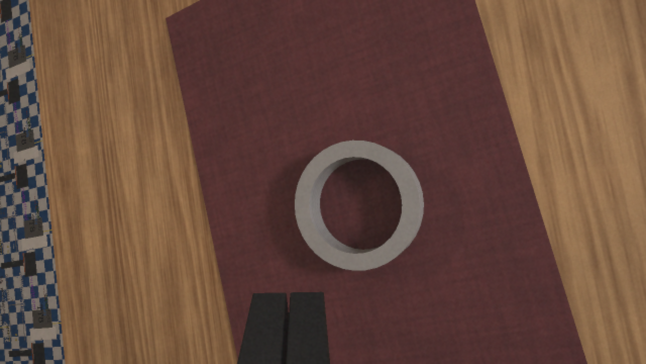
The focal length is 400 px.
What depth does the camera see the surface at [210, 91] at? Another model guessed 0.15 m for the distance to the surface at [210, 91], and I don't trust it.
0.397 m.
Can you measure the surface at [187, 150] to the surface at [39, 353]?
1.728 m.
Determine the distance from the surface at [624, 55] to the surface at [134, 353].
0.511 m.
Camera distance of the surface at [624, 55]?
0.278 m.
